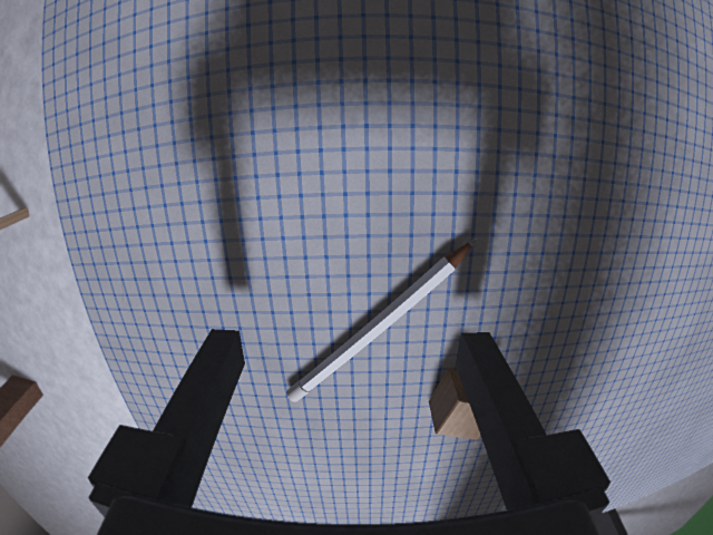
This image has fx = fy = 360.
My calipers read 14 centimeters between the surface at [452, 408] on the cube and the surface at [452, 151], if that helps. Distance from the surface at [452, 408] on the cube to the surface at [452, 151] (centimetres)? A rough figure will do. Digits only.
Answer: 14
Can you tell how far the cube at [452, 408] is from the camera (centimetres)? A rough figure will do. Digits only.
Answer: 19
